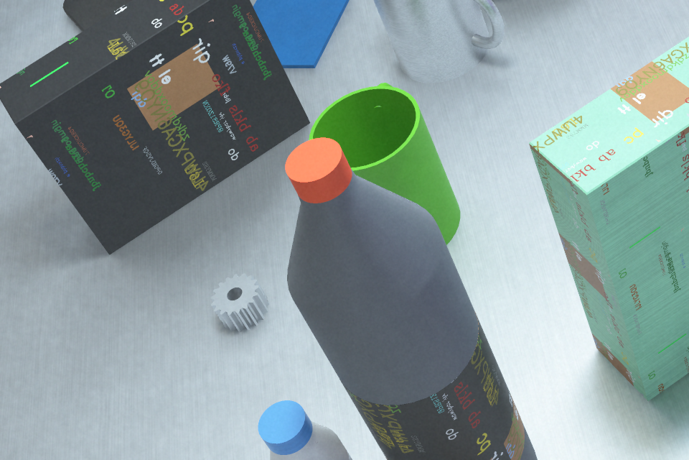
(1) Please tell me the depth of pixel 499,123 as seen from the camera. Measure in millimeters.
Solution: 1071 mm
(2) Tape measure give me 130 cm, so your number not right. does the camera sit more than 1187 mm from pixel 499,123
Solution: yes
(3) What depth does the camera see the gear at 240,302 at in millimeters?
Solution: 1219 mm
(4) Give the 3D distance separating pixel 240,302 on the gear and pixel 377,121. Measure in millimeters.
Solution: 214 mm
